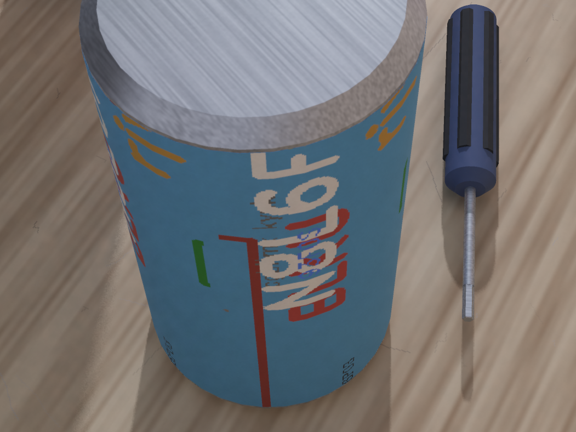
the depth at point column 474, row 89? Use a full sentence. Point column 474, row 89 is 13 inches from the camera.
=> Along the camera's viewing axis, point column 474, row 89 is 13 inches out.
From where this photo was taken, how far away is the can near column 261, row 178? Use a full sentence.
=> Relative to the camera, the can near column 261, row 178 sits at a depth of 8 inches.
